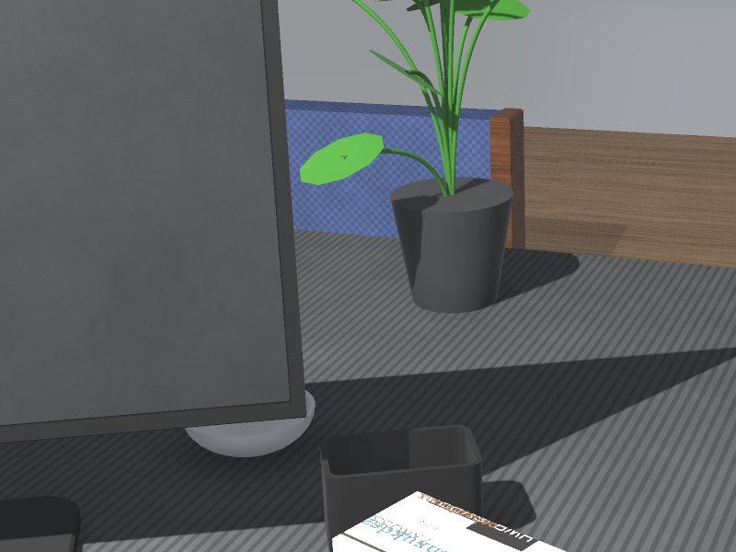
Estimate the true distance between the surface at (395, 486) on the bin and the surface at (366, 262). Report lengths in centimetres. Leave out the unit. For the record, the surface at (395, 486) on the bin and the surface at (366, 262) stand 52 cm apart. 52
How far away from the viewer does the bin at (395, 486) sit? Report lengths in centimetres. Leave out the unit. 81.6
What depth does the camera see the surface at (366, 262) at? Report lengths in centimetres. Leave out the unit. 131.9
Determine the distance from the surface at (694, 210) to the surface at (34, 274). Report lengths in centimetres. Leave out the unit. 386.8
